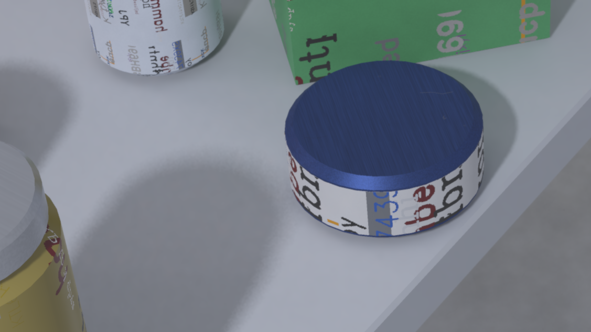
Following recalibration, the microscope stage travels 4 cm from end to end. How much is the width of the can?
8.3 cm
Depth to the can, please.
71.1 cm
